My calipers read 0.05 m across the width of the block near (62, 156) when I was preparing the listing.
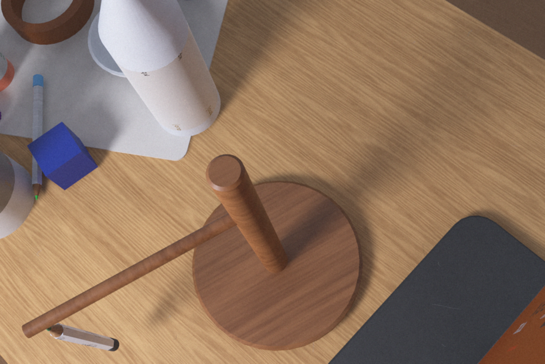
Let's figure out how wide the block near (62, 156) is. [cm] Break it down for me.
Actual size = 5.0 cm, as given
There's nothing to calculate: the width is 5.0 cm.
